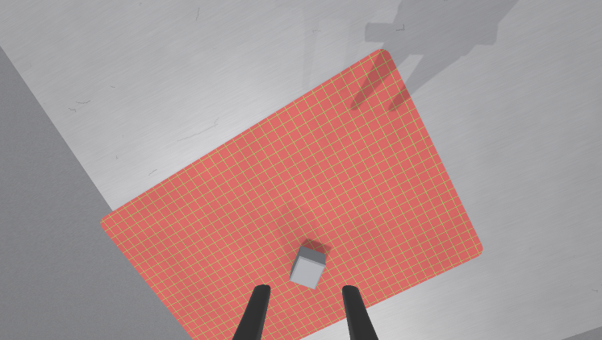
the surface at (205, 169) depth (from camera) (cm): 25.6
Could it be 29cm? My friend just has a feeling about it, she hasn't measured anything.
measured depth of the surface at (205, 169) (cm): 25.6
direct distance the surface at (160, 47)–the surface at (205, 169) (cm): 11.5
